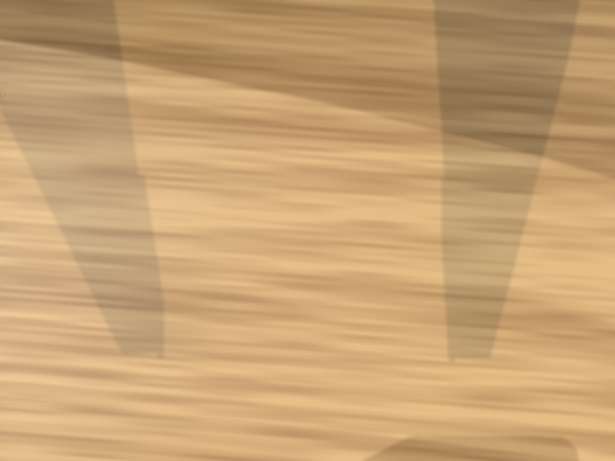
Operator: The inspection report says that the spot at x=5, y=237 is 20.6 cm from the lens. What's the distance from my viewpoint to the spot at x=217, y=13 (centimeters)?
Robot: 20.1 centimetres from the camera.
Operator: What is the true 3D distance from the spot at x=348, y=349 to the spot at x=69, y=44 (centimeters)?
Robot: 8.8 centimetres
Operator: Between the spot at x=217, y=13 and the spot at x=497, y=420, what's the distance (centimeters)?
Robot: It comes to 10.5 centimetres.
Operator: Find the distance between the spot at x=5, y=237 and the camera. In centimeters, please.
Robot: It's 20.6 centimetres away.
